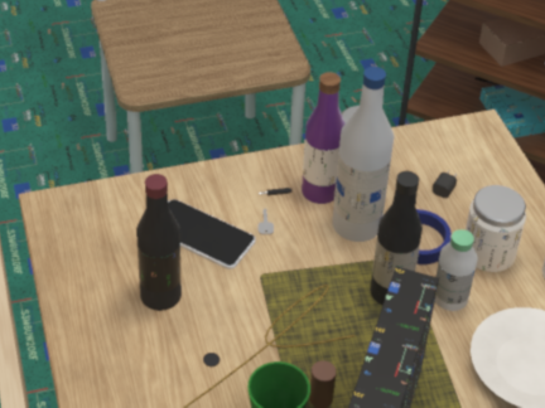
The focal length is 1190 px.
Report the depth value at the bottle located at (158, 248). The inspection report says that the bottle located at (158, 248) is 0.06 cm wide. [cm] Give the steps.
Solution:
0.06 cm can't be right, so I'll go by the picture.
Physical size ≈ 5.7 cm
Opposite edges: (138, 243), (179, 241)
Size in pixels = √((179 − 138)² + (243 − 241)²) = 41 px
Depth = focal length × physical size ÷ size in pixels = 1190 × 5.7 ÷ 41 = 165.4 cm
